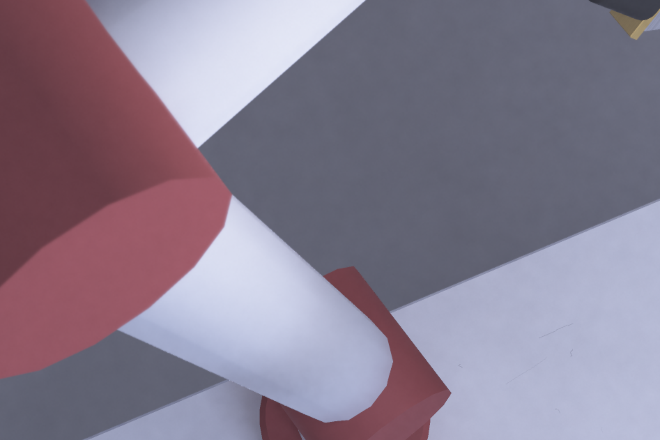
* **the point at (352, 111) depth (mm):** 1959
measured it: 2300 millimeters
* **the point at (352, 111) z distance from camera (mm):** 2300
